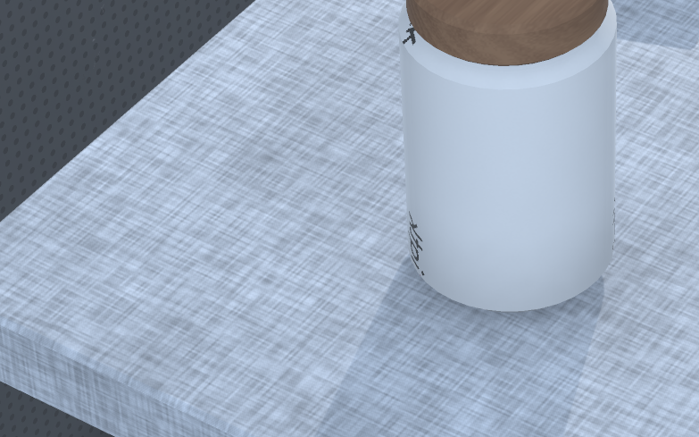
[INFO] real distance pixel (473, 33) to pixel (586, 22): 3 cm
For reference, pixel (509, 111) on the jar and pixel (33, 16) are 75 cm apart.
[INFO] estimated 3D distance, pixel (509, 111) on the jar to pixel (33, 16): 75 cm
